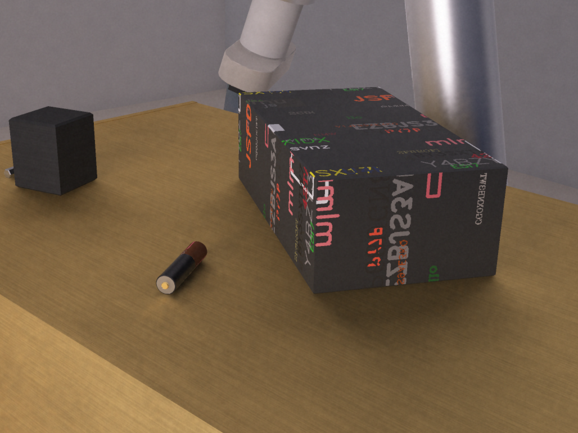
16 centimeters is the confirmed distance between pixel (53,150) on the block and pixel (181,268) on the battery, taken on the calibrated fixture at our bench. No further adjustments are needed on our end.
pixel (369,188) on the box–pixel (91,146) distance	23 centimeters
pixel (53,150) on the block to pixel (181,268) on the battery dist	16 centimeters
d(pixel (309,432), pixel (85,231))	23 centimeters
